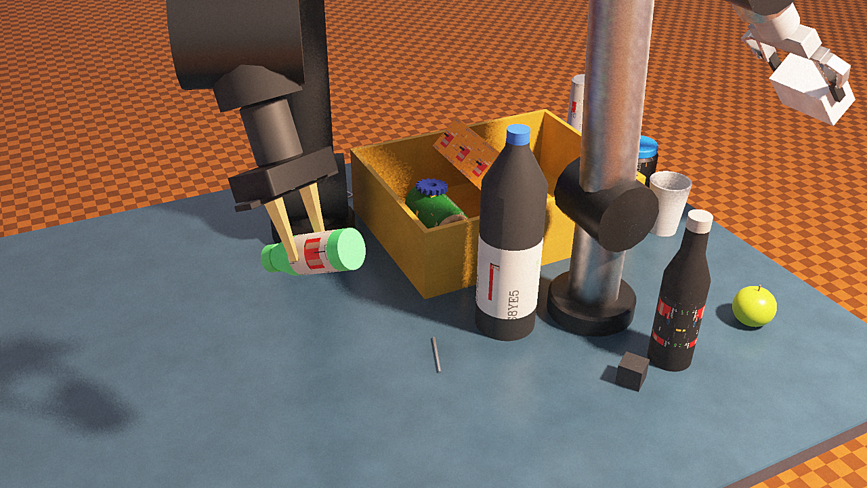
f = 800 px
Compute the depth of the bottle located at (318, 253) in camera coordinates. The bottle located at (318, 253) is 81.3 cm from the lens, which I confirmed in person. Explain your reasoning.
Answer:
Distance = 81.3 cm (from the question)
So the depth is 81.3 cm.
